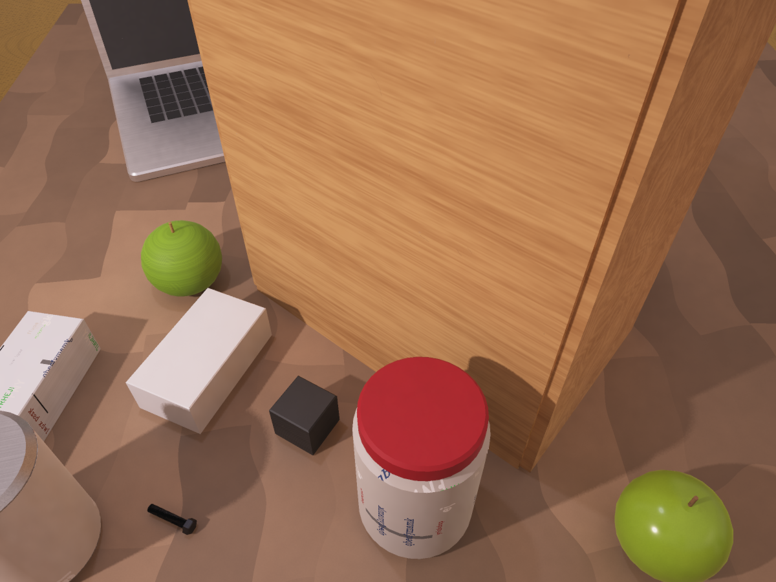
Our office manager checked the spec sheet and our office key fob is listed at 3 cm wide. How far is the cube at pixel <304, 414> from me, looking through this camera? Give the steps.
Actual size ≈ 4.6 cm
Opposite edges: (281, 396), (330, 432)
Size in pixels = √((330 - 281)² + (432 - 396)²) = 61 px
Focal length ≈ 610 px
Distance = focal length × actual size / size in pixels = 610 × 4.6 / 61 = 46.0 cm
